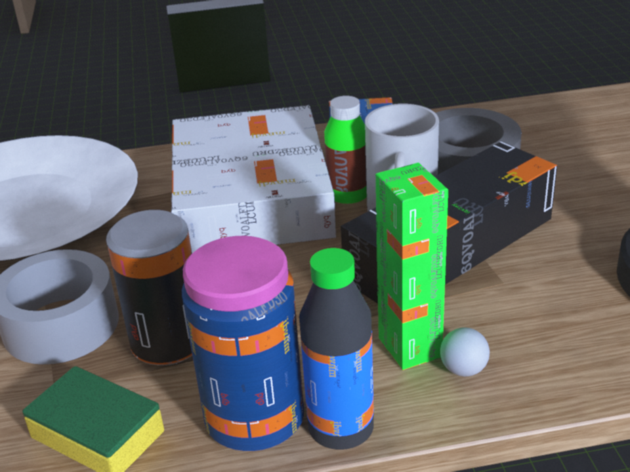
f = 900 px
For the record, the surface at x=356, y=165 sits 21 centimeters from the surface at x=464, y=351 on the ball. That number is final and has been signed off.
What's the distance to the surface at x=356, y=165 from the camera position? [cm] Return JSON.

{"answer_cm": 68}

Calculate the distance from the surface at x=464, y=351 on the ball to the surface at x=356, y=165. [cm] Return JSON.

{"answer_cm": 21}

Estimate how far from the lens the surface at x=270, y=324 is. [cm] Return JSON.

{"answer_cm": 45}

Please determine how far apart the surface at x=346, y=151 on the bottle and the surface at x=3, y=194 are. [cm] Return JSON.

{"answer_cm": 29}

